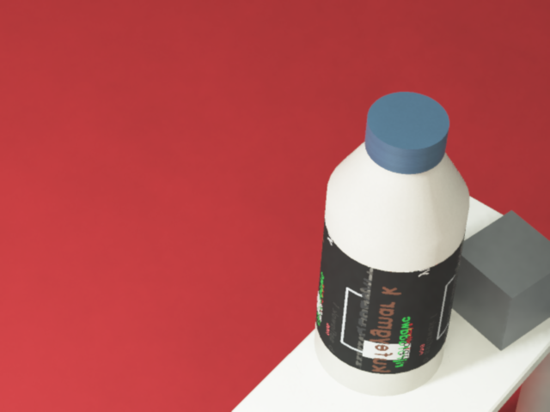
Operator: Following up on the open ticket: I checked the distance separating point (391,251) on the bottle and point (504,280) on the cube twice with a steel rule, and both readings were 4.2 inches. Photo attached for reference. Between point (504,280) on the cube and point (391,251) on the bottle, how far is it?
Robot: 4.2 inches
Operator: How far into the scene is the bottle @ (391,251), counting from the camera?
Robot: Approximately 32.6 inches
